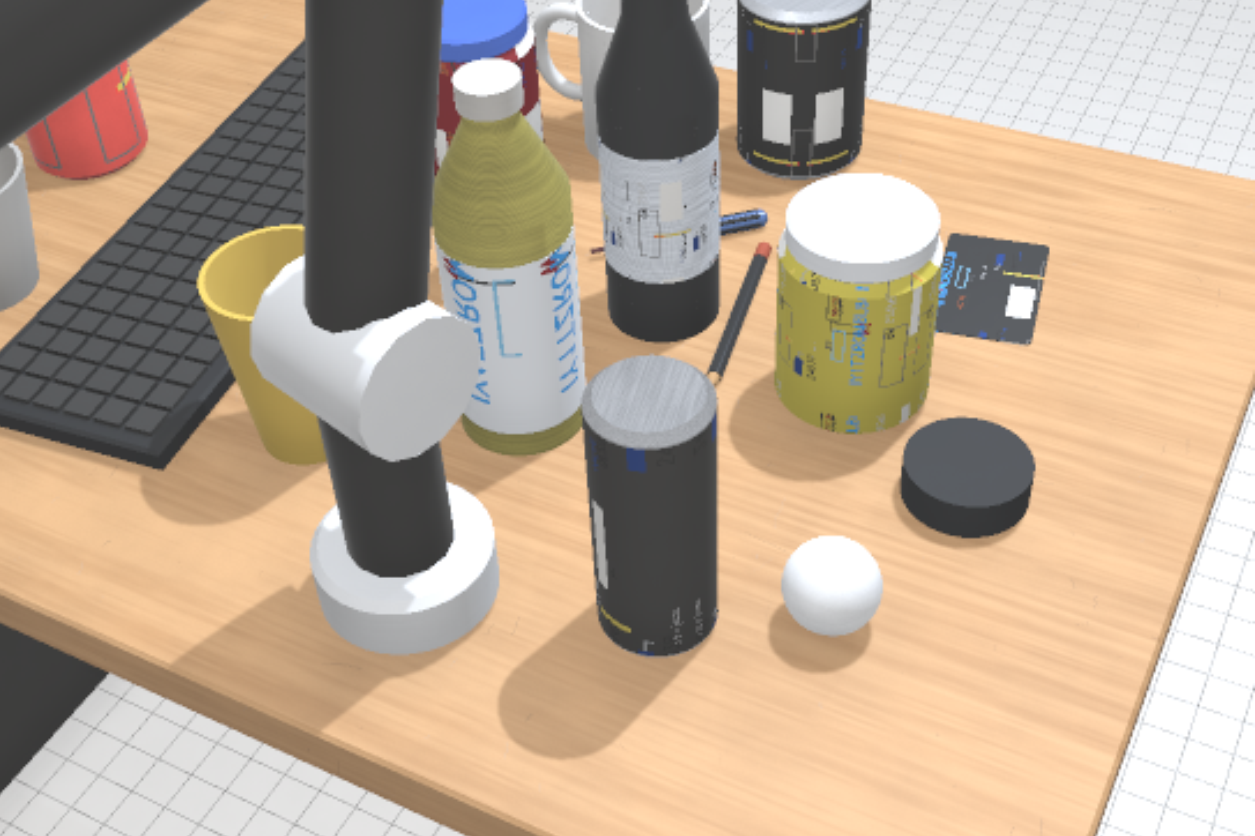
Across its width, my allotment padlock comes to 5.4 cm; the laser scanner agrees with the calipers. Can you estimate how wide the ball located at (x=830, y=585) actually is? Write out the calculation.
Distance ≈ 69.1 cm
Opposite edges: (782, 585), (881, 585)
Apparent size = 881 − 782 = 99 px
Focal length ≈ 1640 px
True size = distance × apparent size ÷ focal length = 69.1 × 99 ÷ 1640 = 4.2 cm
